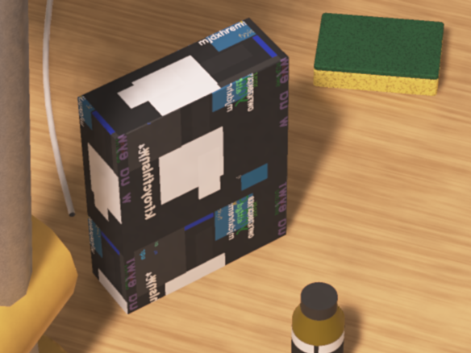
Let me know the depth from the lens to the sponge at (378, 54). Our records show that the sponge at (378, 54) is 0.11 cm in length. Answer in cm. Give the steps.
0.11 cm can't be right, so I'll go by the picture.
Actual size ≈ 11.4 cm
Edge pixels: (316, 48), (440, 59)
Apparent size = sqrt((440 - 316)^2 + (59 - 48)^2) = 124 px
Focal length ≈ 2200 px
Distance = focal length * actual size / apparent size = 2200 * 11.4 / 124 = 202.3 cm
